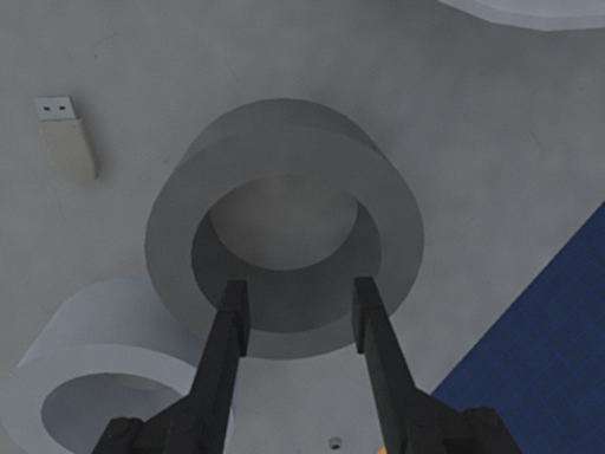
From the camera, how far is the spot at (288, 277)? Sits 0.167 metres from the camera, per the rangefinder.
The depth is 0.167 metres.
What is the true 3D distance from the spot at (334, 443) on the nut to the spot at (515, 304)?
Straight line: 0.41 metres.
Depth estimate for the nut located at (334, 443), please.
Depth: 0.235 metres.
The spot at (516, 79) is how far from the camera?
Depth: 0.137 metres.
